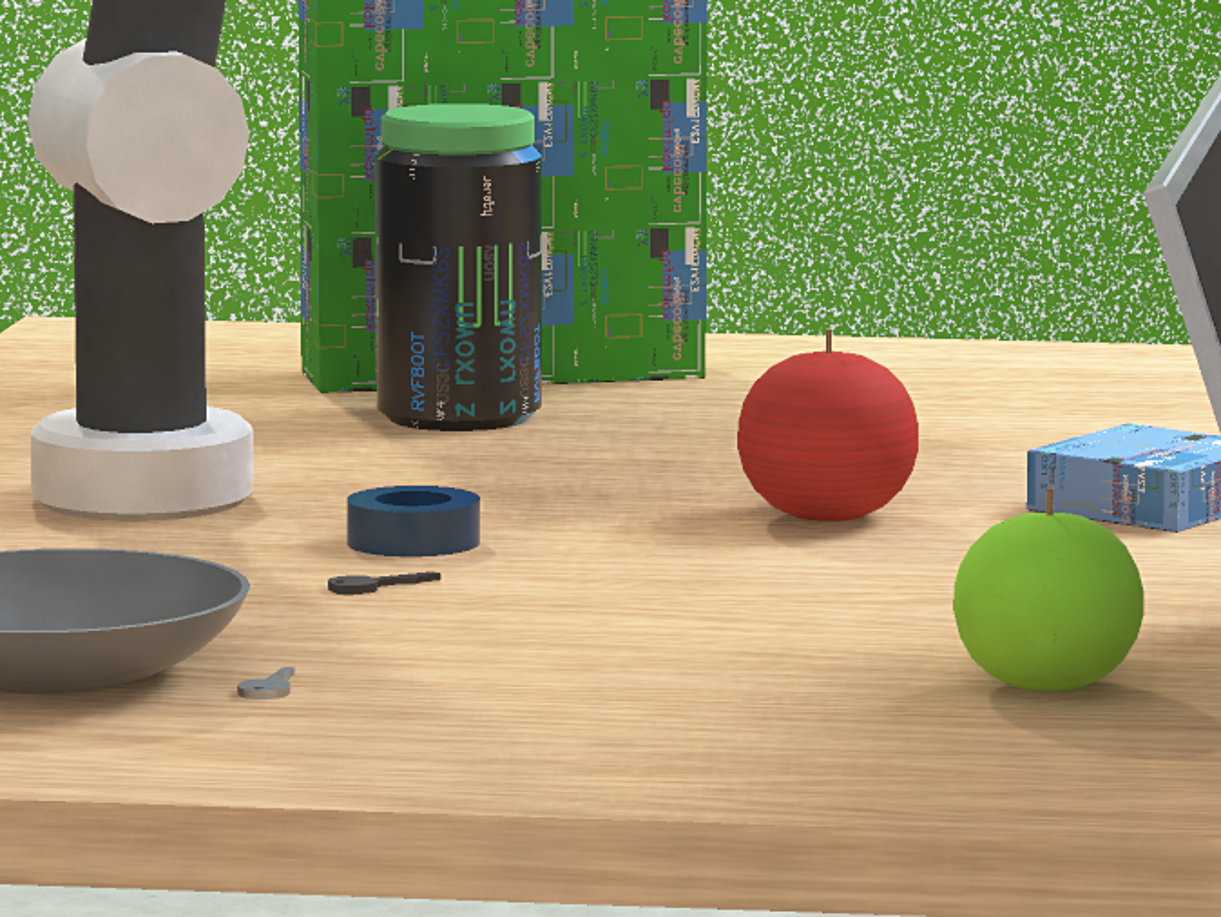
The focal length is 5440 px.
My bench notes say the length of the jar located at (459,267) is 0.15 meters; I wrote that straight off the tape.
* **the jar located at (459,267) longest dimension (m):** 0.15
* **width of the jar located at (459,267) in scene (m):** 0.08
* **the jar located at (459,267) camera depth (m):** 2.48
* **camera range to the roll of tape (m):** 2.23
